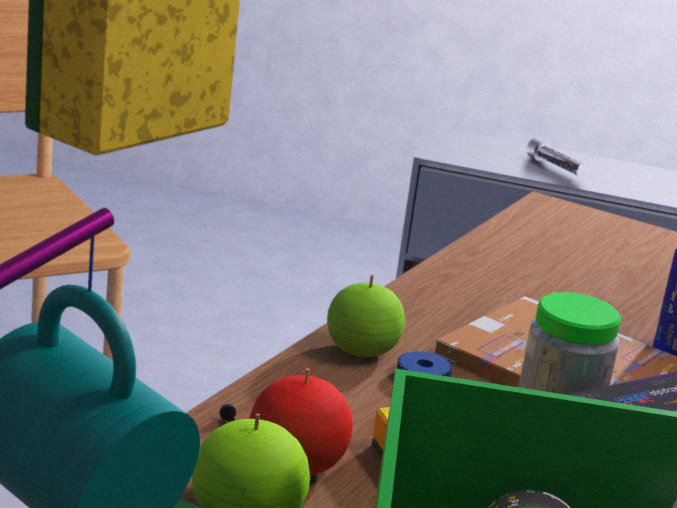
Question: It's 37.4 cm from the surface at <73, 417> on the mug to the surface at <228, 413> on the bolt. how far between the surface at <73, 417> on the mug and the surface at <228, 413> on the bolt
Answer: That's given as 37.4 cm.

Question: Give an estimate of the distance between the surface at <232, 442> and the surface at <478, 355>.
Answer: I get 32.2 cm.

